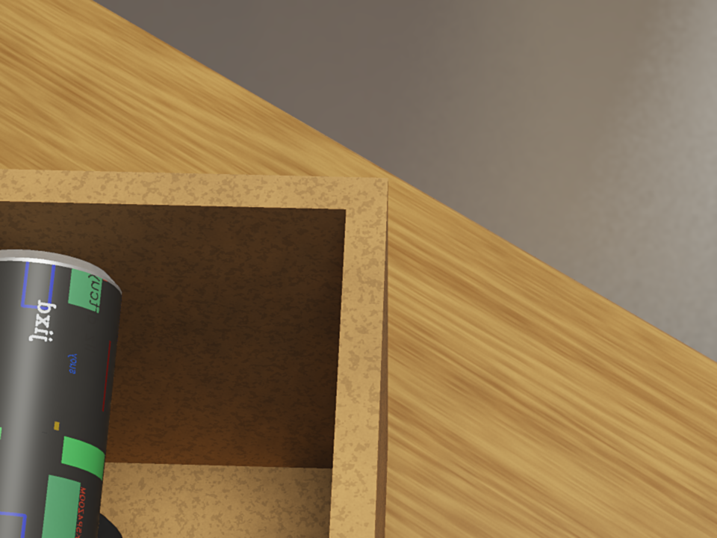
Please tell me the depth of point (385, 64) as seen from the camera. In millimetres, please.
1722 mm
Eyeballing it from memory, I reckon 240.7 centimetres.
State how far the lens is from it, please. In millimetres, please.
1722 mm
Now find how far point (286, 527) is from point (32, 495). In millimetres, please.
191 mm
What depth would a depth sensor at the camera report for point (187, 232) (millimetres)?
632 mm
